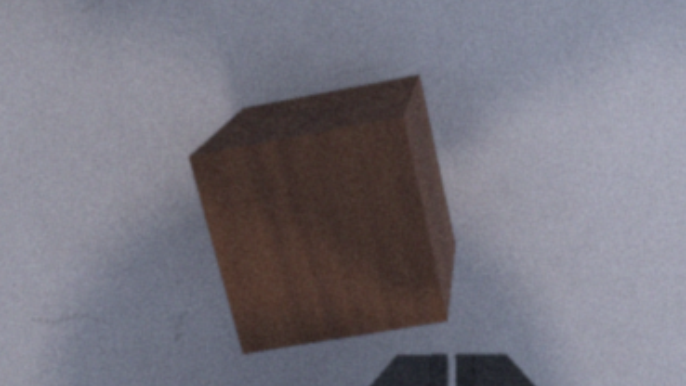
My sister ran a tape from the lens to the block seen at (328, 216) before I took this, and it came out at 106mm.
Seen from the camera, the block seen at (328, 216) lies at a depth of 106mm.
